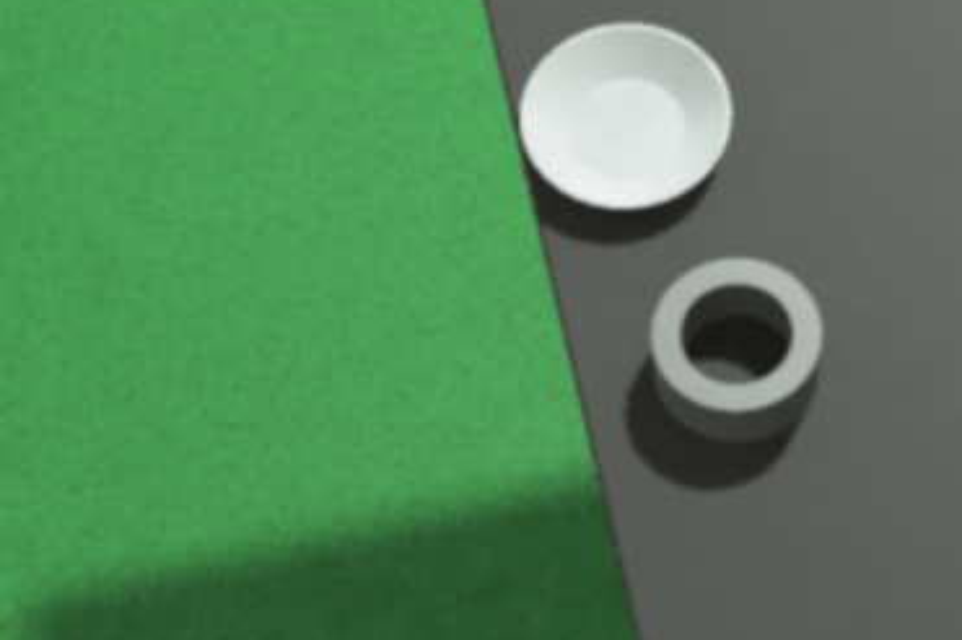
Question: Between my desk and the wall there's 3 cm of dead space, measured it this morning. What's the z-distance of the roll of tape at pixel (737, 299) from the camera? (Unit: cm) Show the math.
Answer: Actual span ~ 11.0 cm
Endpoints: (654, 351), (820, 351)
Span in pixels = 820 - 654 = 166 px
Focal length ~ 5030 px
Distance = focal length * actual span / span in pixels = 5030 * 11.0 / 166 = 333.3 cm
